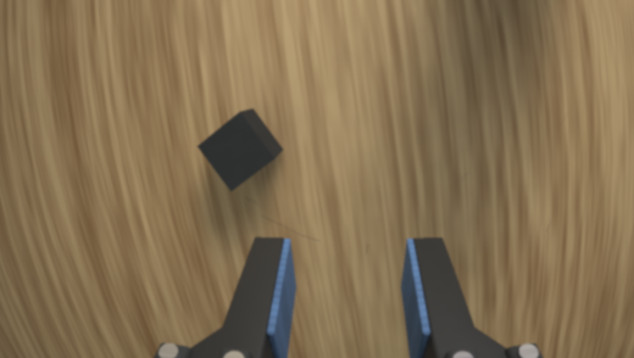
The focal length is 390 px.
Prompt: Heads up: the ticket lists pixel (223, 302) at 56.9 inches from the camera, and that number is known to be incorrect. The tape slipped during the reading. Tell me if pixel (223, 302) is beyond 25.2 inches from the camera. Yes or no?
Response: No.

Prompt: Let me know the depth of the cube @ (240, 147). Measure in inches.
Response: About 6.3 inches.

